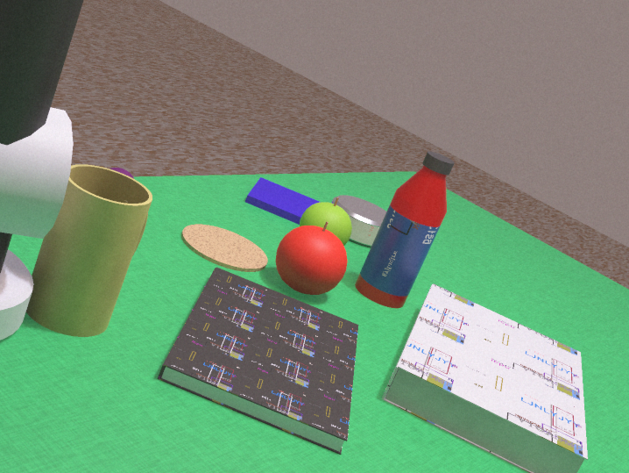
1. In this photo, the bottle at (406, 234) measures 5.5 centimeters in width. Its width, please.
5.5 centimeters wide.
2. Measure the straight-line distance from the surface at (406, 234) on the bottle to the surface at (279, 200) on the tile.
It comes to 23.7 centimeters.
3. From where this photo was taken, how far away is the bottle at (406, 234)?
It's 97.8 centimeters away.
